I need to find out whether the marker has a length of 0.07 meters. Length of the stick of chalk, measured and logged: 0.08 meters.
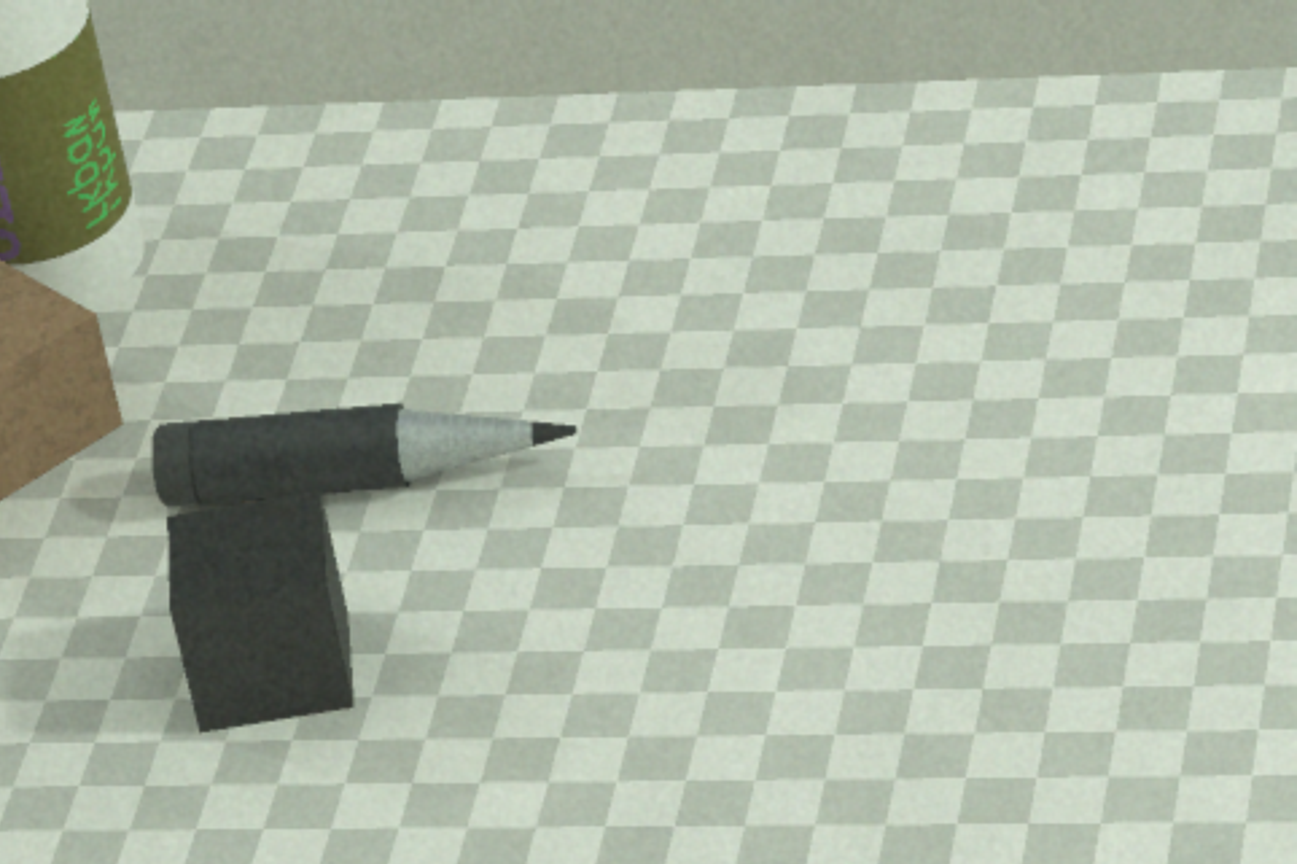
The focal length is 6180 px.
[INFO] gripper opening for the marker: 0.02 meters
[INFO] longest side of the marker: 0.09 meters
